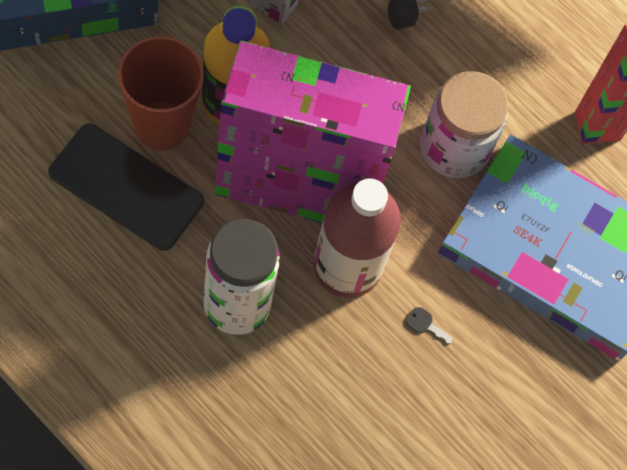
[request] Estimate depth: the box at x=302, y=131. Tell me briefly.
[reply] The camera is 1.29 metres from the box at x=302, y=131.
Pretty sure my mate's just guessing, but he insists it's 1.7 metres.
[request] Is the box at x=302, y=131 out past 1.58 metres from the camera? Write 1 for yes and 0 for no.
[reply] 0
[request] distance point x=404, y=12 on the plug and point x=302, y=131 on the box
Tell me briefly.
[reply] roughly 0.29 metres
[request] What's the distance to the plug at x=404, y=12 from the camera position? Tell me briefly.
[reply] Close to 1.52 metres.
